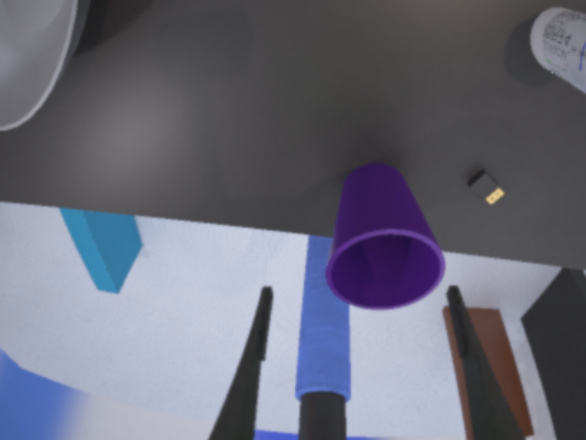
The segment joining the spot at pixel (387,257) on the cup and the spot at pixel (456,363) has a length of 162.7 centimeters.
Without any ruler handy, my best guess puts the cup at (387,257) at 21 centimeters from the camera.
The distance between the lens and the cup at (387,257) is 23 centimeters.
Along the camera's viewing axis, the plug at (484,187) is 22.4 centimeters out.
